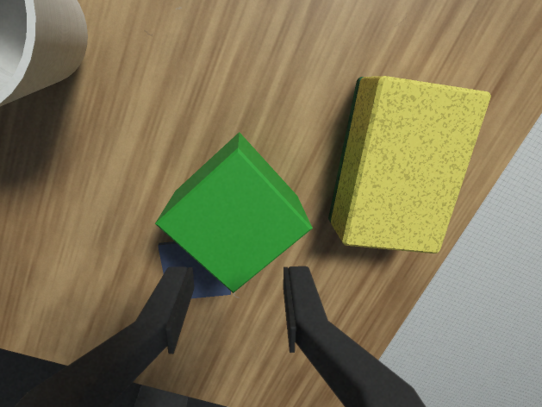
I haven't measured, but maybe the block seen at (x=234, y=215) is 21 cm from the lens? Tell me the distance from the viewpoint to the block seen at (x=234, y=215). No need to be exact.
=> Approx. 18 cm.
